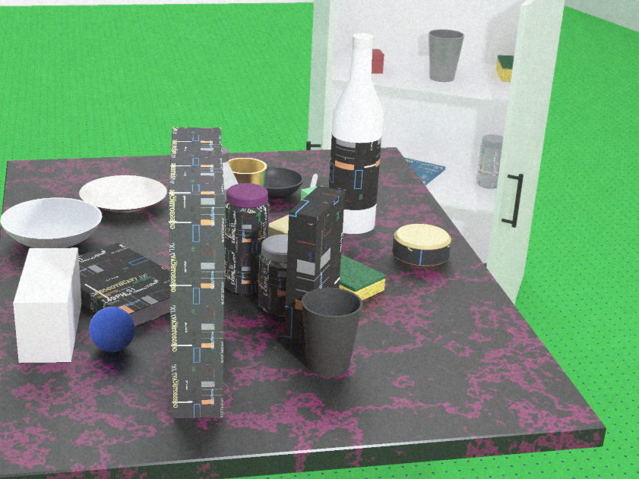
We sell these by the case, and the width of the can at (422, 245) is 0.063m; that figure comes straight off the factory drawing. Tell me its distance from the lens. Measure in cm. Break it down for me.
True size = 6.3 cm (as stated)
Endpoints: (393, 245), (450, 245)
Apparent size = 450 - 393 = 57 px
Focal length ≈ 1110 px
Depth = focal length * true size / apparent size = 1110 * 6.3 / 57 = 122.7 cm
